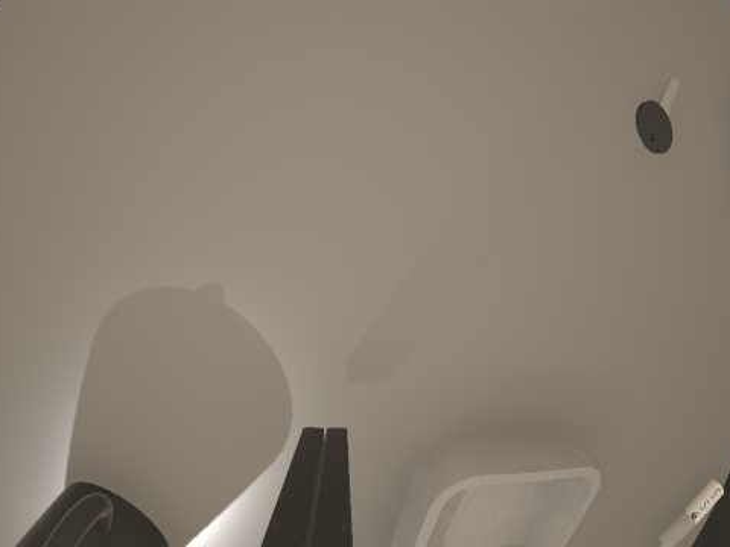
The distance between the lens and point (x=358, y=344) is 0.124 m.
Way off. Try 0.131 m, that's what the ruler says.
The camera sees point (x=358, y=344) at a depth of 0.131 m.
